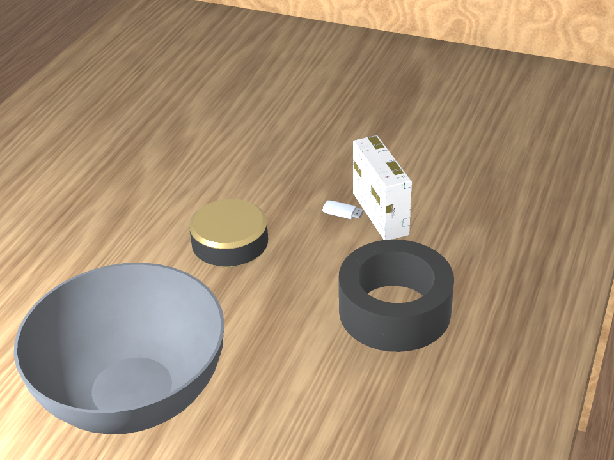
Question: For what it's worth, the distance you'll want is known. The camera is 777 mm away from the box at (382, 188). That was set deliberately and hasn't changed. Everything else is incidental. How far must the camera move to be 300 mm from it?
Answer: 477 mm

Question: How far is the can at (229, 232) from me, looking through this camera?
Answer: 778 mm

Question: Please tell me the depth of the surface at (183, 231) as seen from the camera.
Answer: 821 mm

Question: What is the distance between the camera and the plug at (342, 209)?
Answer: 826 mm

